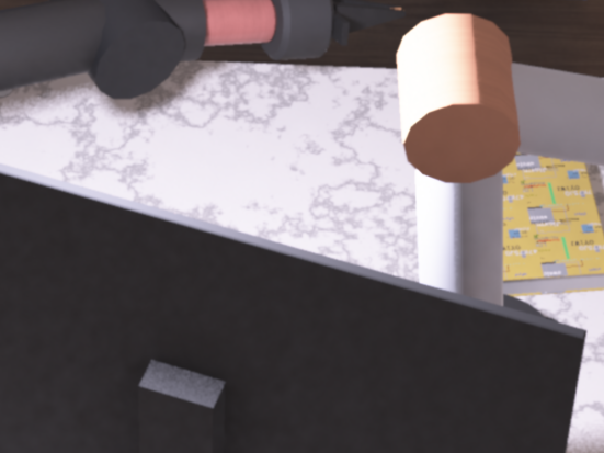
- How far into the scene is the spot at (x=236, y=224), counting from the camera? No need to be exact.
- 248 centimeters
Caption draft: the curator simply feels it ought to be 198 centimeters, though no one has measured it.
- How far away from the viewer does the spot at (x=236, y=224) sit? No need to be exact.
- 248 centimeters
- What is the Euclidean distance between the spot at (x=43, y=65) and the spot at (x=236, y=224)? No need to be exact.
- 24 centimeters
